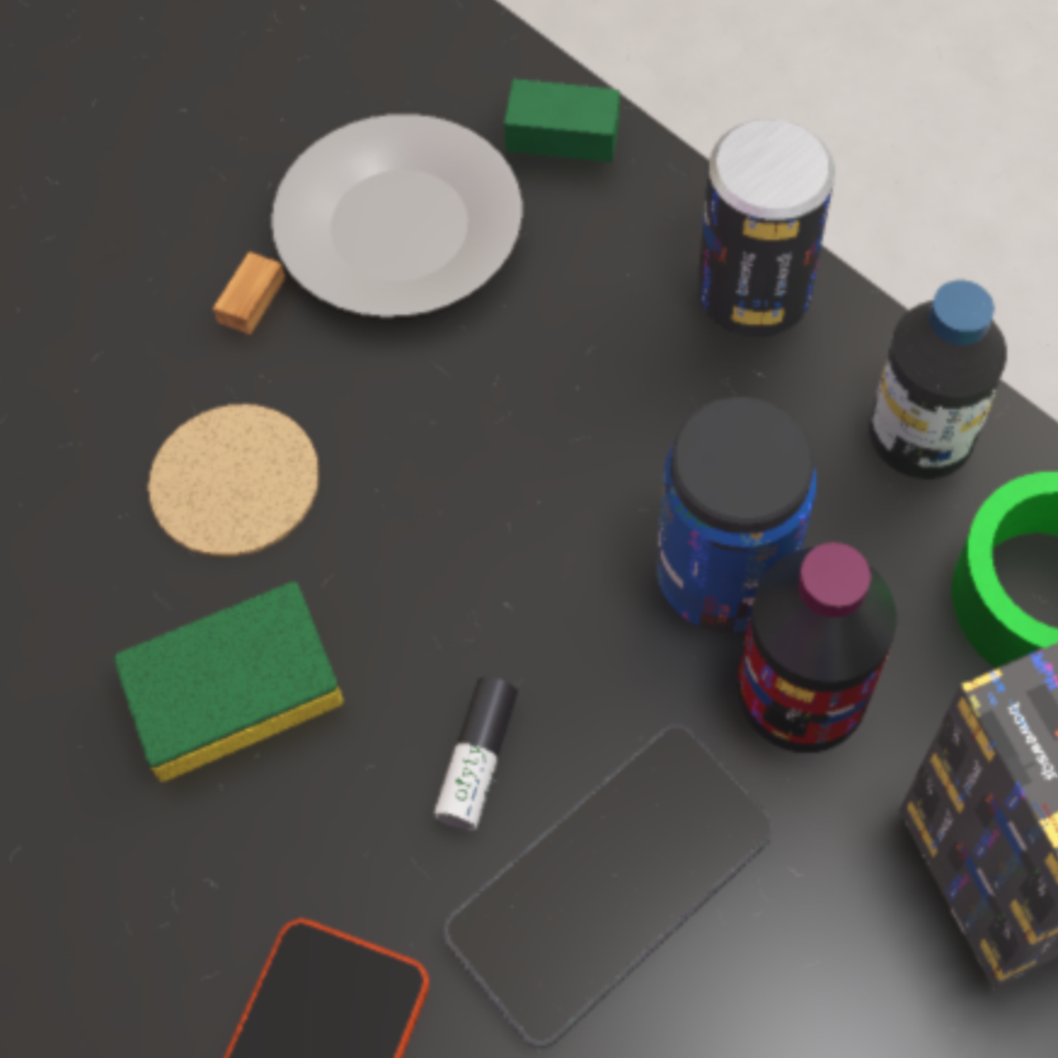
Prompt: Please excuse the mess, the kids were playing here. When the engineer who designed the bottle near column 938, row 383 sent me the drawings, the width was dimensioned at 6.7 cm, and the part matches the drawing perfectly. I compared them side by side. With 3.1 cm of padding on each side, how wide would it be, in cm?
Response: 12.9 cm

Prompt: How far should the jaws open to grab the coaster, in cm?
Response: approx. 10.4 cm

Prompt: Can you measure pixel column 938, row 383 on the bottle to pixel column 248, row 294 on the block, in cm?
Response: approx. 45.9 cm

